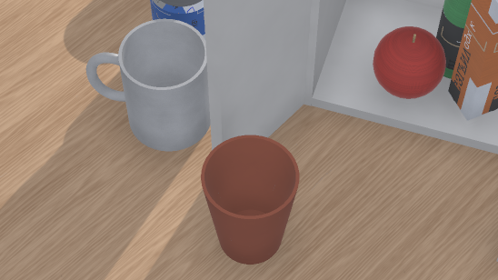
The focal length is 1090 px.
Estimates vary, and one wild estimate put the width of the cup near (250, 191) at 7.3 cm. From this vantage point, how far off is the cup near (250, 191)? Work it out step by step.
Actual size: about 7.8 cm
Edges: (209, 211), (298, 184)
Size in the image = sqrt((298 - 209)^2 + (211 - 184)^2) = 93 px
Depth = focal length * actual size / size in the image = 1090 * 7.8 / 93 = 91.4 cm
